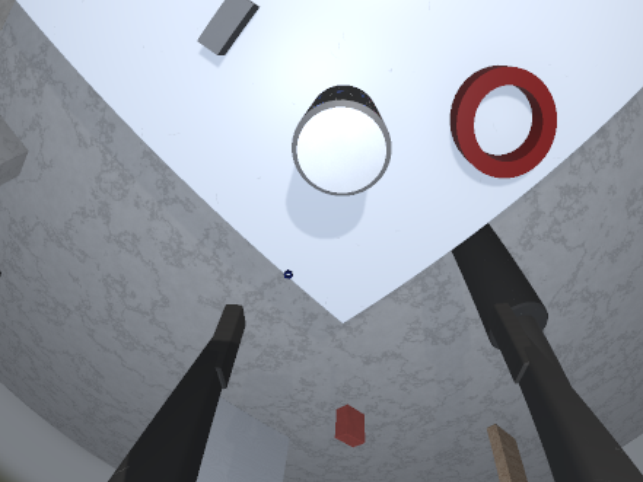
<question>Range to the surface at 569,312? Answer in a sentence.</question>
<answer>The depth is 1516 millimeters.</answer>
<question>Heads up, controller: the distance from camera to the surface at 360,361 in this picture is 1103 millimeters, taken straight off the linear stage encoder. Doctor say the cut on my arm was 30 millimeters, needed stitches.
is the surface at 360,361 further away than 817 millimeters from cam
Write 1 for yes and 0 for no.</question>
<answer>1</answer>
